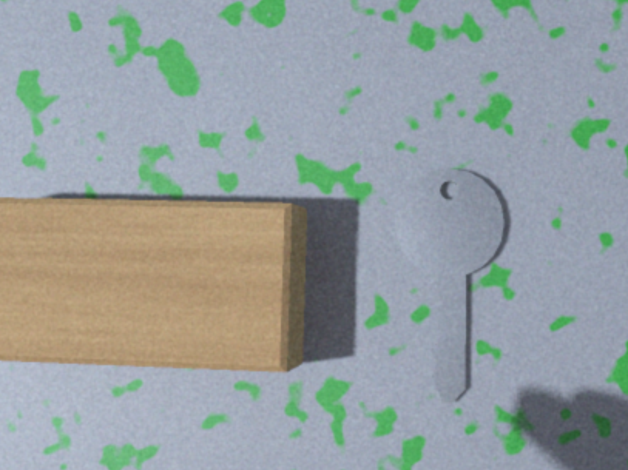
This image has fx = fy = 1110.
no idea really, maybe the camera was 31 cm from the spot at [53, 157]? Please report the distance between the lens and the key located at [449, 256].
23.4 cm

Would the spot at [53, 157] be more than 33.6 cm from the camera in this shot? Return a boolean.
False

